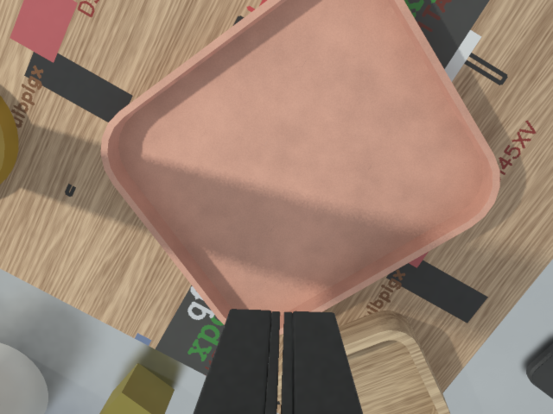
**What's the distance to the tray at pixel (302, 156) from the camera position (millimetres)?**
Somewhere near 342 mm.

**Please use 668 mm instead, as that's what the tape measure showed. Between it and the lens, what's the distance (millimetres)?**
668 mm.

